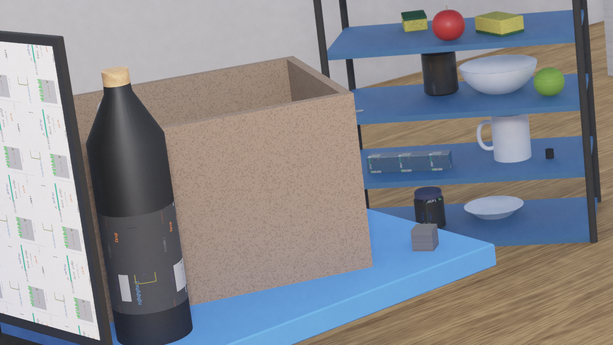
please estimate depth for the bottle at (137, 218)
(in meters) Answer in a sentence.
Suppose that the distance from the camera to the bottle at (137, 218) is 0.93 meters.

That's 0.93 meters.

